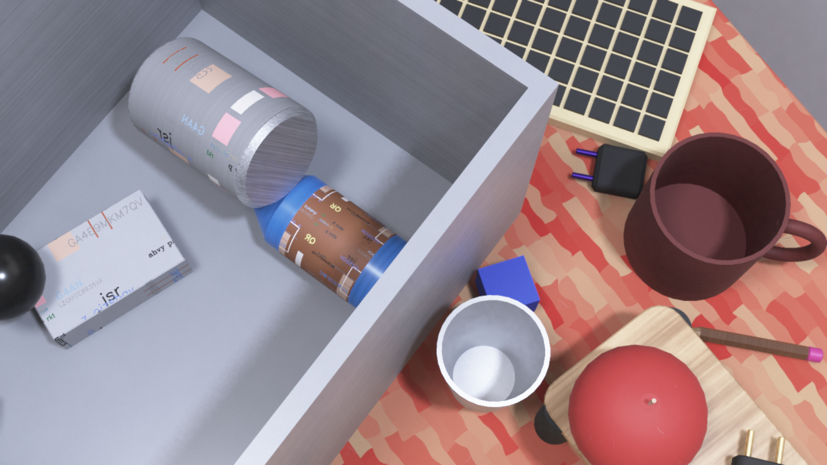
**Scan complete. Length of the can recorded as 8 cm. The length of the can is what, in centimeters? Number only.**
8

